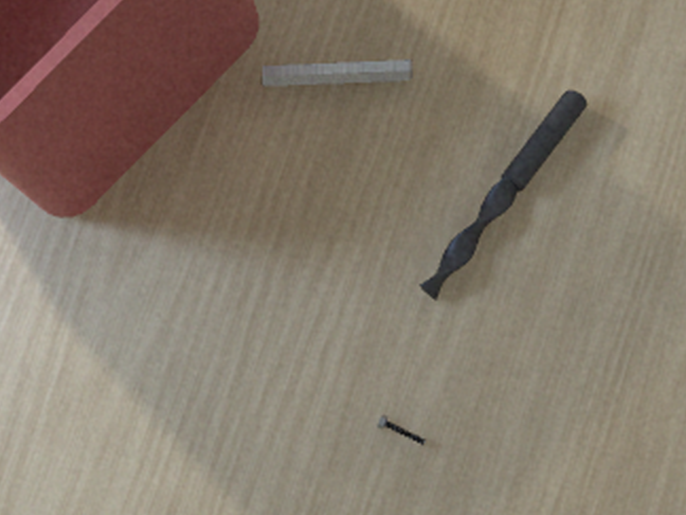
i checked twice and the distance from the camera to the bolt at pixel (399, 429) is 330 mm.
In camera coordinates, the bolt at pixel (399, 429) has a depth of 330 mm.
